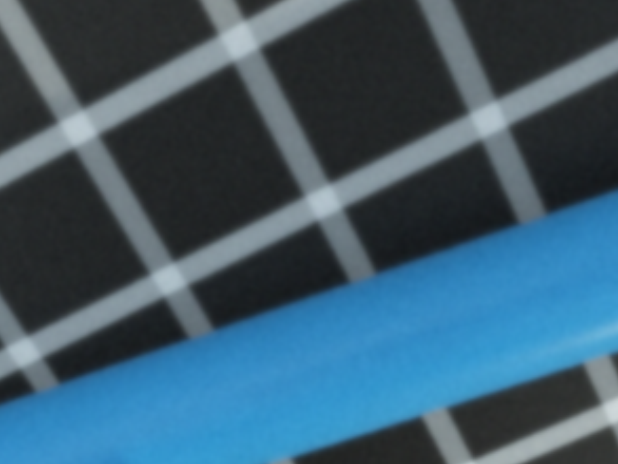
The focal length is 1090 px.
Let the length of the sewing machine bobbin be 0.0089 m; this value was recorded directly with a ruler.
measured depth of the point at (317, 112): 0.083 m
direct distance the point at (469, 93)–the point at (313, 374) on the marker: 0.024 m
